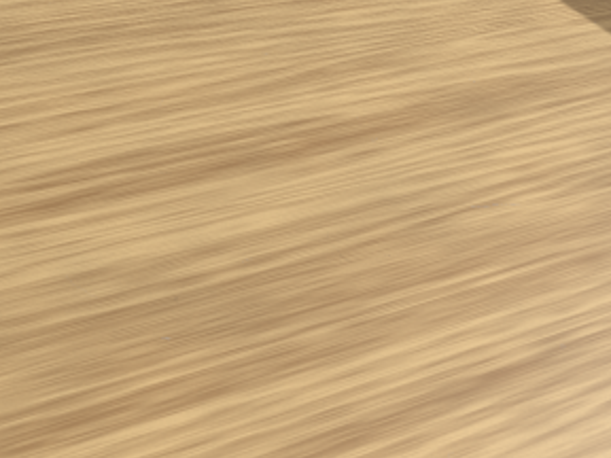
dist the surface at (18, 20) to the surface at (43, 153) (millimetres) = 89
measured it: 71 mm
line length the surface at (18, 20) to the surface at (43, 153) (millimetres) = 71
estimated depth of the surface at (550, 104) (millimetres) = 292
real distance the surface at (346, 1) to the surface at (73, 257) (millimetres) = 142
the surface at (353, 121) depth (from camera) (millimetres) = 281
